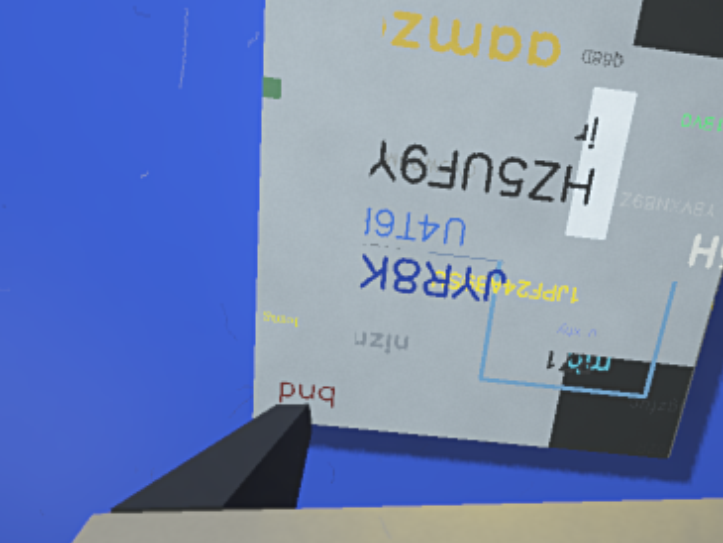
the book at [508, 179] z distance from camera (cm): 19
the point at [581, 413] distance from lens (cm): 21
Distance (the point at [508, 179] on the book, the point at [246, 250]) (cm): 8
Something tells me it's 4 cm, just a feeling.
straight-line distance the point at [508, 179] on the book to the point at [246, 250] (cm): 8
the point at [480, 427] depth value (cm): 22
